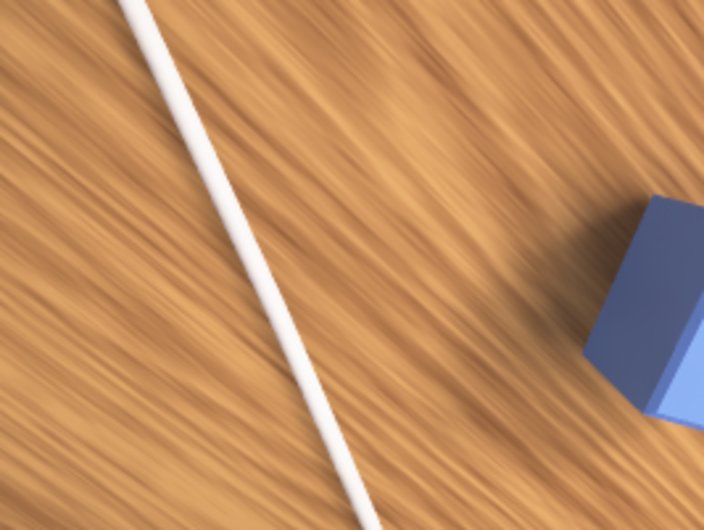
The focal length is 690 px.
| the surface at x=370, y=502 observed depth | 13.9 centimetres. |
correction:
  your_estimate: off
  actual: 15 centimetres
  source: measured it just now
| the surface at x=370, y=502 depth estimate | 15 centimetres. |
